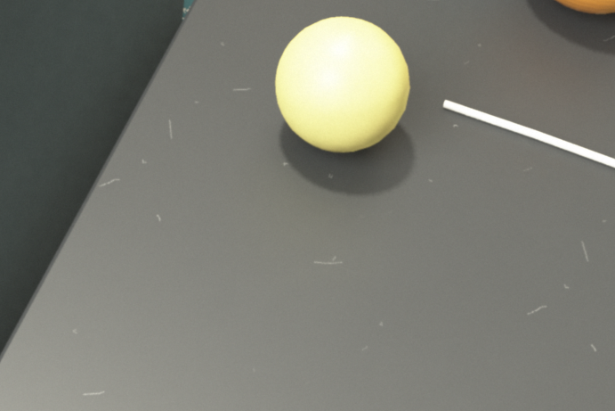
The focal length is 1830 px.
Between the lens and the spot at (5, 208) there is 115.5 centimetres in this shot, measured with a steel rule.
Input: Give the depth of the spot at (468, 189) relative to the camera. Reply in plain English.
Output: Measured from the camera, the spot at (468, 189) is 60.9 centimetres away.
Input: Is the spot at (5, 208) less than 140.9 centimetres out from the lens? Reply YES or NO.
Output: YES
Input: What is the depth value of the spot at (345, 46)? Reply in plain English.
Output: Along the camera's viewing axis, the spot at (345, 46) is 58.5 centimetres out.
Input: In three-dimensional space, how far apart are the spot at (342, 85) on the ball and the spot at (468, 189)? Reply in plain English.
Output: From the spot at (342, 85) on the ball to the spot at (468, 189) it is 6 centimetres.
